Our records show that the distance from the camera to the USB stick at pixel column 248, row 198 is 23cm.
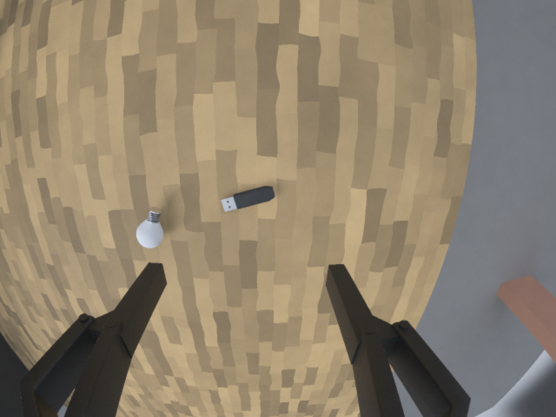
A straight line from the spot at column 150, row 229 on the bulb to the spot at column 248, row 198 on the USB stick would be 9.6cm long.
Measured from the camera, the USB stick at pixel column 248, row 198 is 23cm away.
